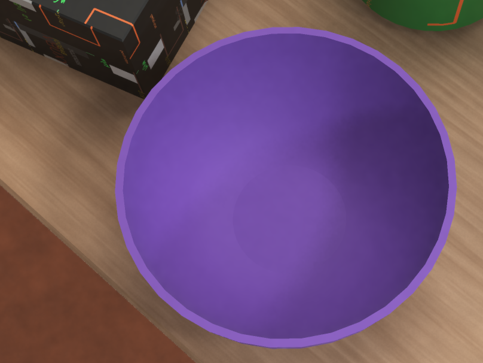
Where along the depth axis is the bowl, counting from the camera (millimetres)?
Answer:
356
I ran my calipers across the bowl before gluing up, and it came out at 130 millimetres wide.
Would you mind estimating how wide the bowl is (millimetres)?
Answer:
130
